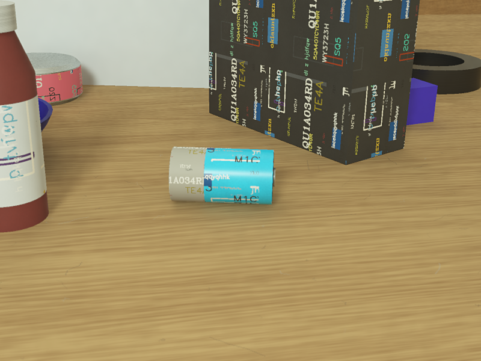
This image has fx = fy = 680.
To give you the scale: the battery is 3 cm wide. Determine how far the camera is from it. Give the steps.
Actual size ~ 3.0 cm (given)
Endpoints: (221, 202), (223, 148)
Size in the image = sqrt((223 - 221)**2 + (202 - 148)**2) = 54 px
Distance = focal length * actual size / size in the image = 680 * 3.0 / 54 = 37.8 cm
